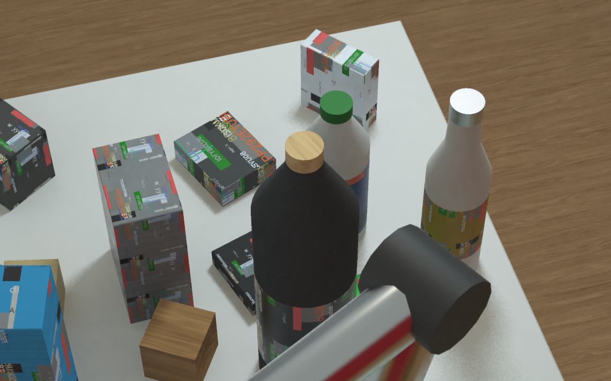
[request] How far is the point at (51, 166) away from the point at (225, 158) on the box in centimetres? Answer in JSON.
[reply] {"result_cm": 17.9}
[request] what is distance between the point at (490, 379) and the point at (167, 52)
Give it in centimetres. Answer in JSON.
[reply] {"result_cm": 155.5}
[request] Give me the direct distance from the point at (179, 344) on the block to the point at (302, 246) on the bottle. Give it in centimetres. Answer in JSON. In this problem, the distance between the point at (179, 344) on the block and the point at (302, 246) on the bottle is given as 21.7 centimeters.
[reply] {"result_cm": 21.7}
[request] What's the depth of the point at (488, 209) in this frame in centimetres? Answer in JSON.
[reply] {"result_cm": 251.6}
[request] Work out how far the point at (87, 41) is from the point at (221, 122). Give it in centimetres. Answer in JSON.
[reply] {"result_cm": 134.4}
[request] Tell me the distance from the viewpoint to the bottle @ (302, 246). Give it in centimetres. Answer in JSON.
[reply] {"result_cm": 113.4}
